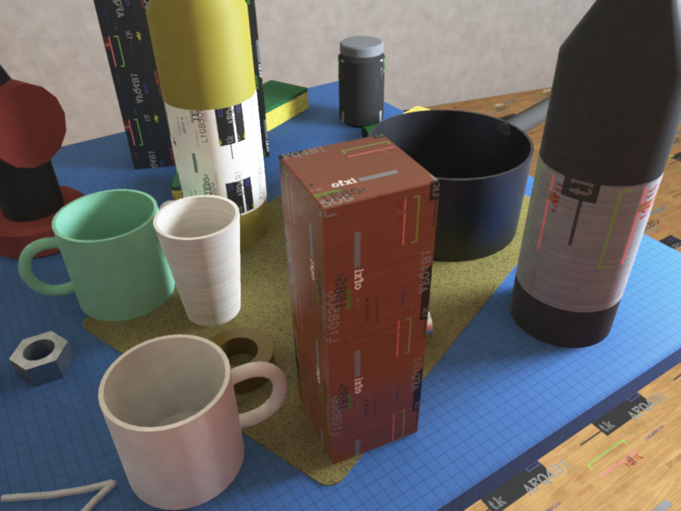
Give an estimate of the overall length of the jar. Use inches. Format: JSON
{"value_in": 4.9}
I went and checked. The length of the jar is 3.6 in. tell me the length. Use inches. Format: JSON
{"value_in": 3.6}
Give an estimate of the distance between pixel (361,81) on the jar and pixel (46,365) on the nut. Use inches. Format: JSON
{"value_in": 16}
